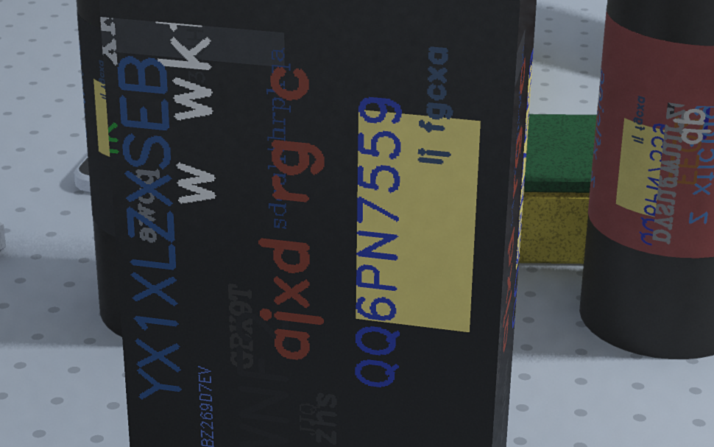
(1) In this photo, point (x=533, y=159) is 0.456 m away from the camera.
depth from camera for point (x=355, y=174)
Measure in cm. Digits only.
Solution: 25.9
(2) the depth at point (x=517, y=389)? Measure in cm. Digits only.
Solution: 39.8
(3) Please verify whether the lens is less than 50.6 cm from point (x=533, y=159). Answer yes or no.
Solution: yes
